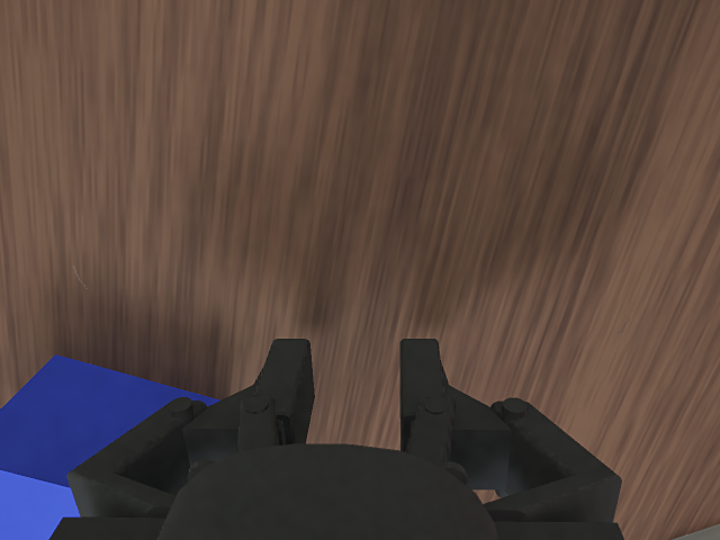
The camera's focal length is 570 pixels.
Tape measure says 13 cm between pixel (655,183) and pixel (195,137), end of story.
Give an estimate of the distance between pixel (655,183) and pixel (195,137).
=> Straight line: 13 cm.
